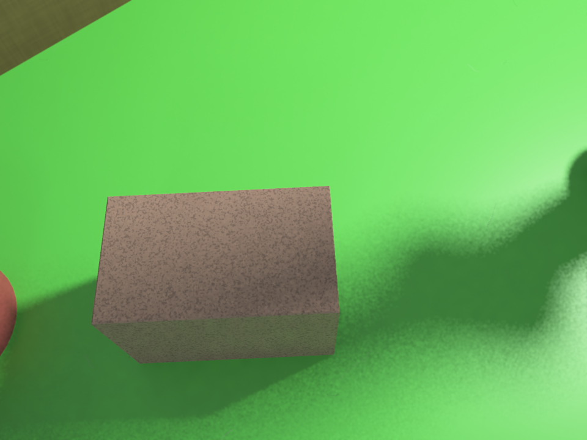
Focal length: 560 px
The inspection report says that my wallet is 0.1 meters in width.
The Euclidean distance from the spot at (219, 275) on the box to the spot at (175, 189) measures 0.139 meters.
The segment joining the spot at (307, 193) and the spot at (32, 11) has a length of 0.53 meters.
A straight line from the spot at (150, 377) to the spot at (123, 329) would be 0.075 meters long.
